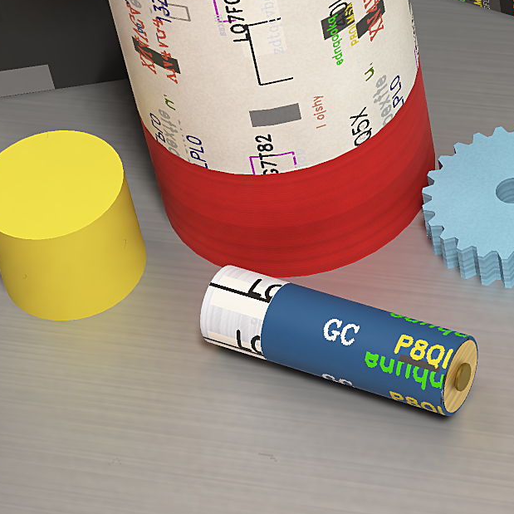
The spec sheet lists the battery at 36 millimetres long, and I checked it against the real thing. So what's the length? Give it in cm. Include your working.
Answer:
Real size ≈ 3.6 cm (from the question)
No estimate is needed, so the answer is 3.6 cm.
